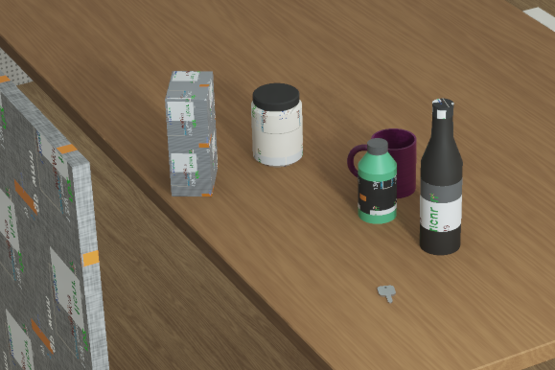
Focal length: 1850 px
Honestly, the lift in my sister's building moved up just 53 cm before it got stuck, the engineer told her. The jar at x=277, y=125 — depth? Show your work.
Actual size: about 12.8 cm
Edge pixels: (277, 83), (277, 166)
Size in the image = 166 - 83 = 83 px
Depth = focal length * actual size / size in the image = 1850 * 12.8 / 83 = 285.3 cm
